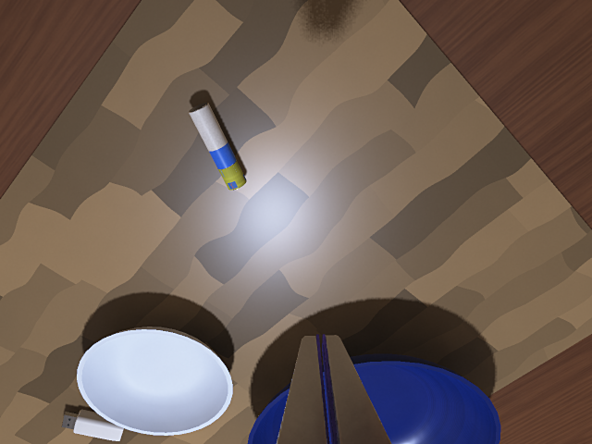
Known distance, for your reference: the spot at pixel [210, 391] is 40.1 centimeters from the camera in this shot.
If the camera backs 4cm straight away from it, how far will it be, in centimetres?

44.1cm

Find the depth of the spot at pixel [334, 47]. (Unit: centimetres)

27.4cm

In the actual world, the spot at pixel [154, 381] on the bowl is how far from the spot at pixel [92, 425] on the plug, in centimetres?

8cm

